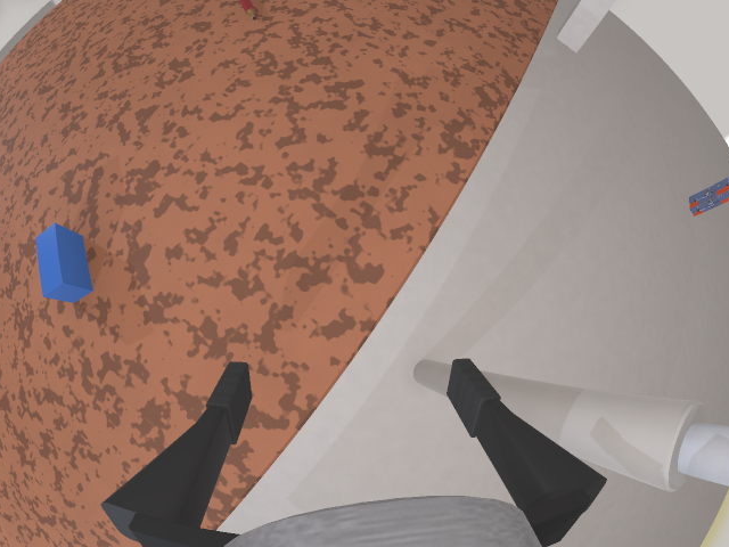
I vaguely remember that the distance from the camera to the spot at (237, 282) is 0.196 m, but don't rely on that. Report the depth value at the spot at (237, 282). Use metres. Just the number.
0.168

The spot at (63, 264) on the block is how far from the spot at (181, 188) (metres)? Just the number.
0.091

